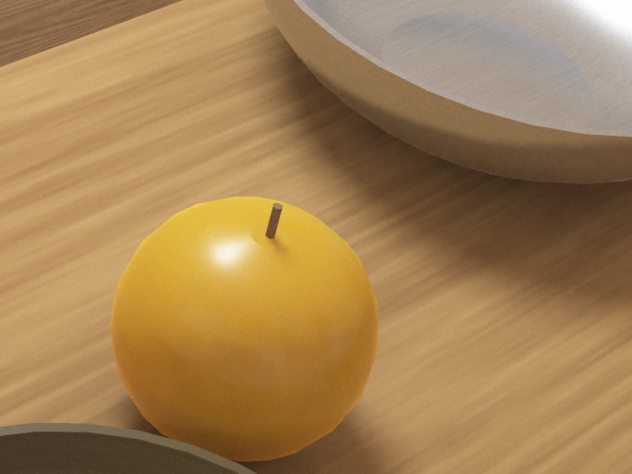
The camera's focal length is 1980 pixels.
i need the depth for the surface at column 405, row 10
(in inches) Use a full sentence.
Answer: The z-distance from the camera to the surface at column 405, row 10 is 28.8in.
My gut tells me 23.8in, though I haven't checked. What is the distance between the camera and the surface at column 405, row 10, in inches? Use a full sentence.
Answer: The camera sees the surface at column 405, row 10 at a depth of 28.8in.
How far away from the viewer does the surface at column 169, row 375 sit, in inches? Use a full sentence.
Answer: The distance from the camera to the surface at column 169, row 375 is 20in.
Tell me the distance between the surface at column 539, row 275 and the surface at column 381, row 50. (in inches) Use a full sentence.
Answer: In the real scene, the surface at column 539, row 275 and the surface at column 381, row 50 are separated by 4.6in, point to point.
